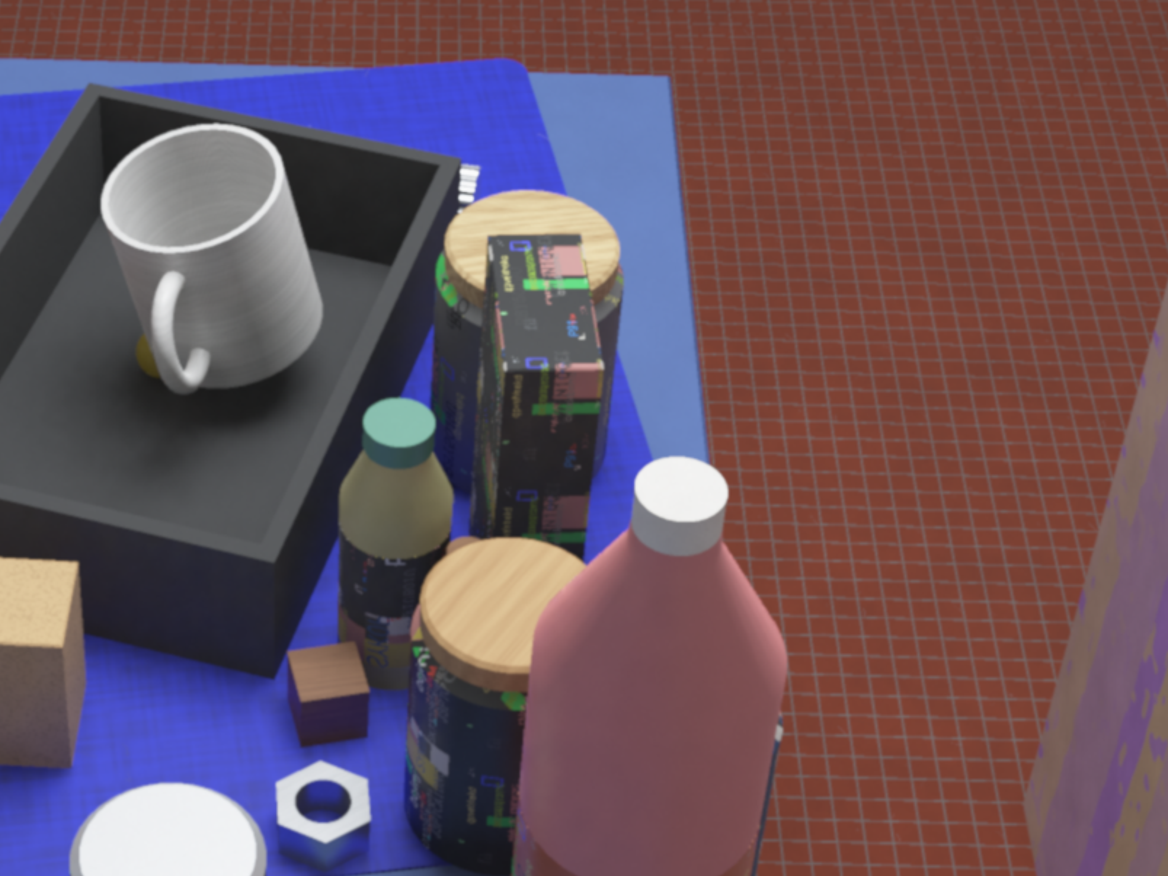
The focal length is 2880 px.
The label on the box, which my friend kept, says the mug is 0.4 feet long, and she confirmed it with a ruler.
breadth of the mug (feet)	0.3
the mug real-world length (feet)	0.4
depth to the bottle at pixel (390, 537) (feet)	3.9
